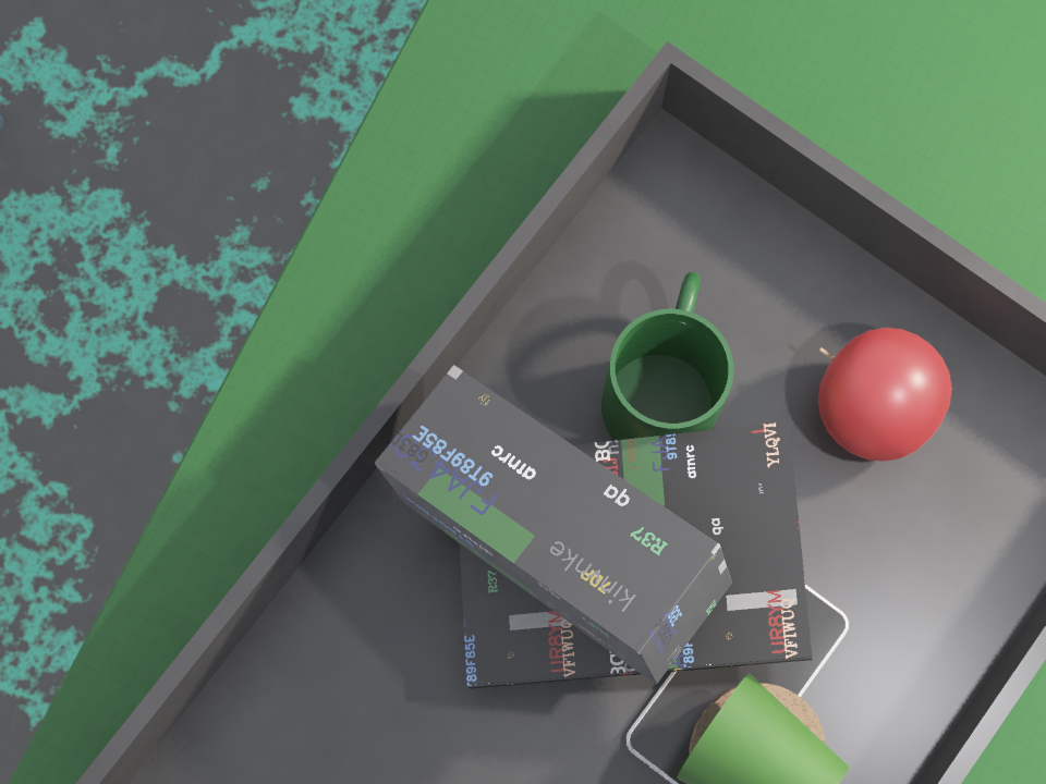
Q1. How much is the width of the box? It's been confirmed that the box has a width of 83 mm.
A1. The width of the box is 83 mm.

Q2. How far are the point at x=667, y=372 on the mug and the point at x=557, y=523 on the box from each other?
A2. The straight-line distance between the point at x=667, y=372 on the mug and the point at x=557, y=523 on the box is 199 mm.

